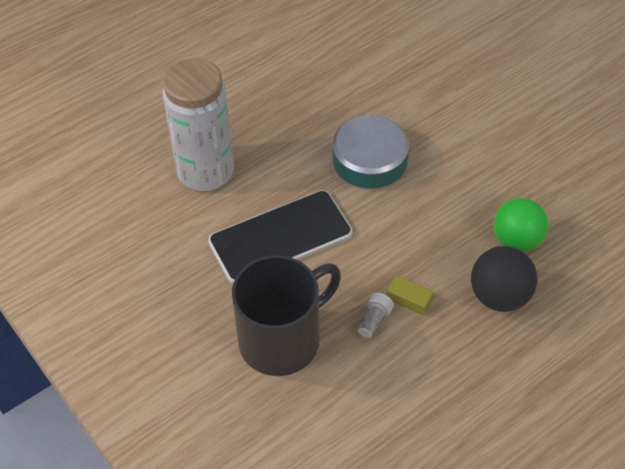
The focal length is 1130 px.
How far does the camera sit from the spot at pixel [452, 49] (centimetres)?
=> 138.1 cm
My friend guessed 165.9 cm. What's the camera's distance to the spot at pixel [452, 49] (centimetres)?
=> 138.1 cm
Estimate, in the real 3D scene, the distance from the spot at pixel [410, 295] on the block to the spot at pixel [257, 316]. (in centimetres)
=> 15.8 cm
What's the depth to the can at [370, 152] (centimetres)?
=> 124.2 cm
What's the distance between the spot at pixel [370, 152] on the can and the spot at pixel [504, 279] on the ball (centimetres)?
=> 22.5 cm
